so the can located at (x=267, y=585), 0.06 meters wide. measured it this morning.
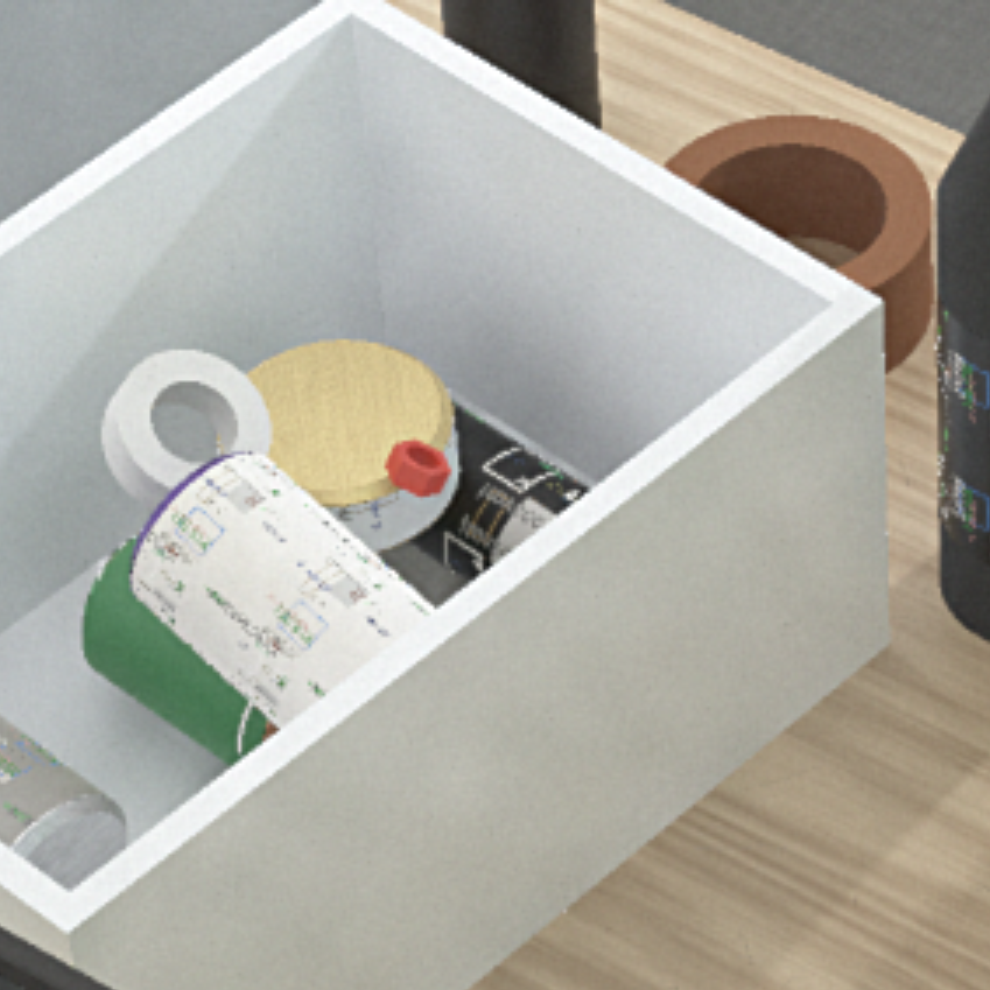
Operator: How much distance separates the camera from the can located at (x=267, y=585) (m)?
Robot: 1.77 meters from the camera.
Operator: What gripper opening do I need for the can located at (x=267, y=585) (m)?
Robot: 0.06 meters
